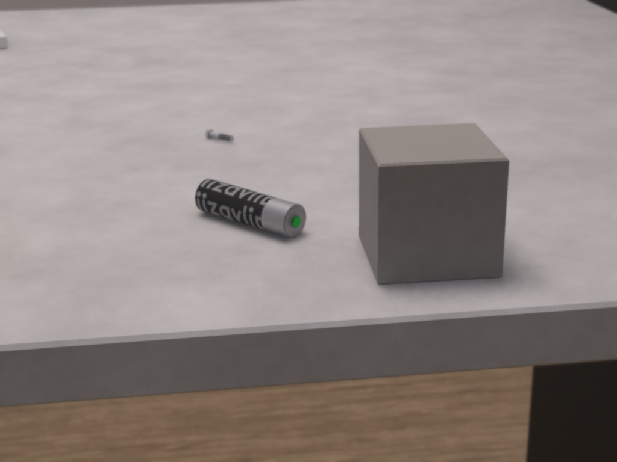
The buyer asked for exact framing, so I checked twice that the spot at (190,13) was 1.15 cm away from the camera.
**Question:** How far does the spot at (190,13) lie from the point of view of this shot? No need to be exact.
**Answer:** Roughly 1.15 metres. The 1.15 cm figure must have the wrong number or unit.

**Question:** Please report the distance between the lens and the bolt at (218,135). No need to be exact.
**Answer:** approximately 0.7 metres

